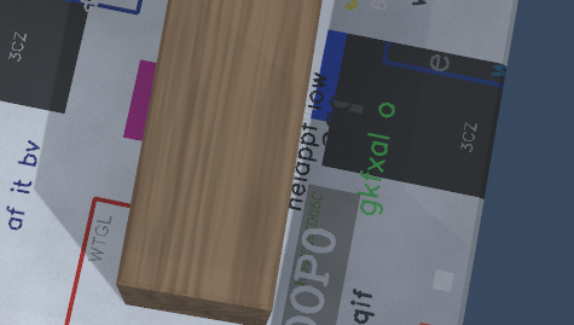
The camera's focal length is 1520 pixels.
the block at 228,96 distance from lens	45.3 centimetres
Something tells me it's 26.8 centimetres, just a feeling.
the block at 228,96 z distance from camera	45.3 centimetres
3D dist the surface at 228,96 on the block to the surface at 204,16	2.6 centimetres
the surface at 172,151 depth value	44.9 centimetres
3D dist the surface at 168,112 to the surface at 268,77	3.2 centimetres
